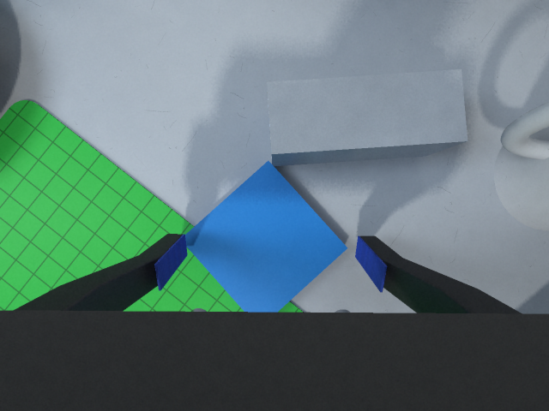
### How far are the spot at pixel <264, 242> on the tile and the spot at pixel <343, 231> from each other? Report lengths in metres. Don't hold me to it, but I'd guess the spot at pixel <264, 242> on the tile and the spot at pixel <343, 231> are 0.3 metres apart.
My estimate is 0.053 metres.

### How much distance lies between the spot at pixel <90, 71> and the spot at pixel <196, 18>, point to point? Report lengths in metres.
I'd say 0.08 metres.

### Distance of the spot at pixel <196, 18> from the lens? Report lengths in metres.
Roughly 0.146 metres.

